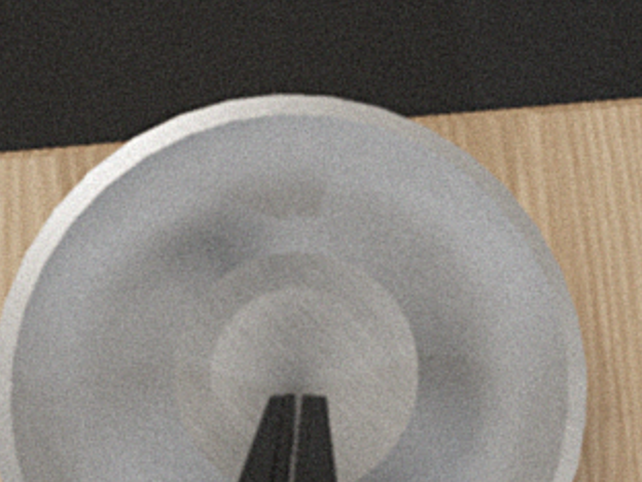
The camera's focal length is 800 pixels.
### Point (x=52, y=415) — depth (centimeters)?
13.7 centimeters

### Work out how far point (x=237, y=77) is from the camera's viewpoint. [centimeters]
83 centimeters

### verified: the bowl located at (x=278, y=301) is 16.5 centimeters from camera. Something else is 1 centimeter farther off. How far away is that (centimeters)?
17.5 centimeters

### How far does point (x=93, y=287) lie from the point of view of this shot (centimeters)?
14.5 centimeters

